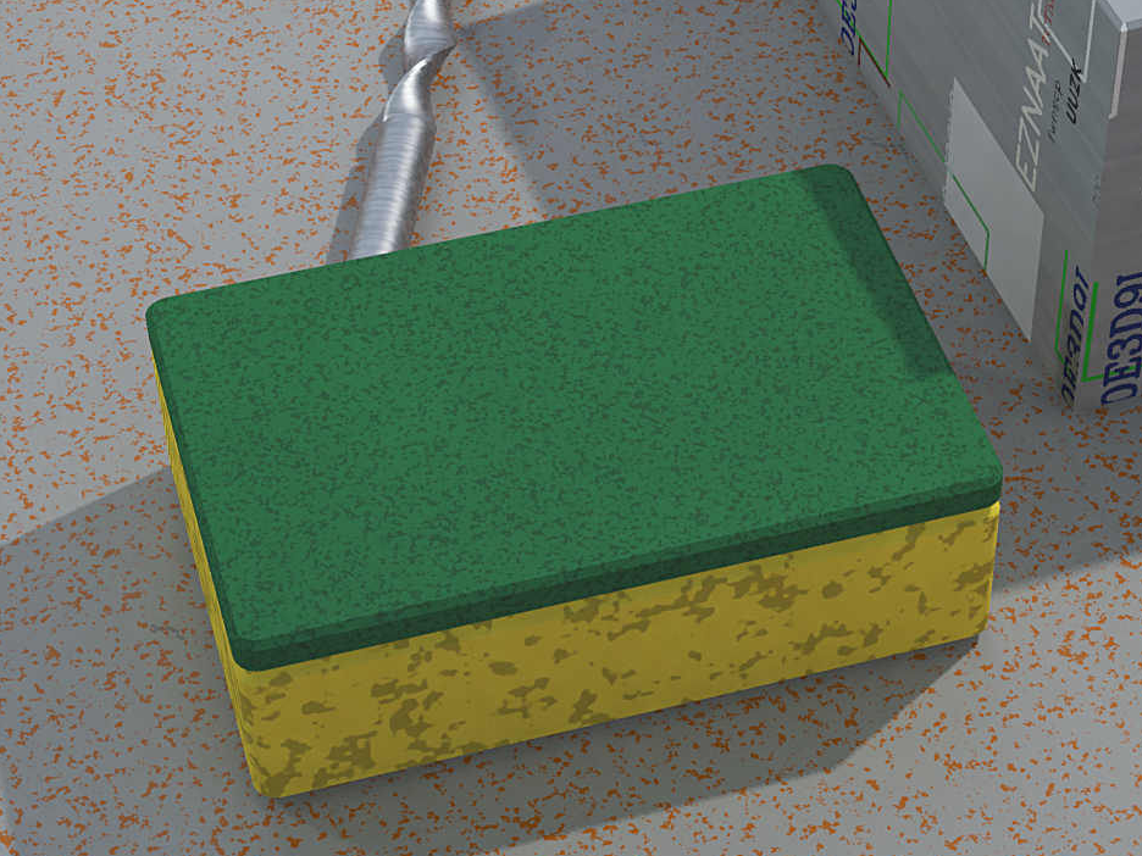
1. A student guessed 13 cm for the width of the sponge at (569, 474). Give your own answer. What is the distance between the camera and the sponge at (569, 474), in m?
The depth is 0.423 m.
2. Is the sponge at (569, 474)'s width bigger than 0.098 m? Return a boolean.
False
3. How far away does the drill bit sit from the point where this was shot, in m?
Somewhere near 0.519 m.
